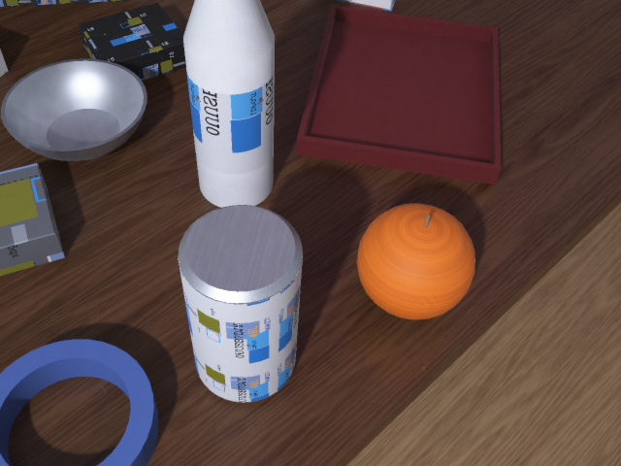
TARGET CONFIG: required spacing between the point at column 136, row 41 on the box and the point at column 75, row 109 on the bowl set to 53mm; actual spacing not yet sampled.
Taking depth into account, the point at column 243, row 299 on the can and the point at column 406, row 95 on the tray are 354mm apart.
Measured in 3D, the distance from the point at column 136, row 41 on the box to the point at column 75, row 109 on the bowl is 86mm.
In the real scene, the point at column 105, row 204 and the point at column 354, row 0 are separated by 365mm, point to point.
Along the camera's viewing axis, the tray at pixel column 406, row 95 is 631mm out.
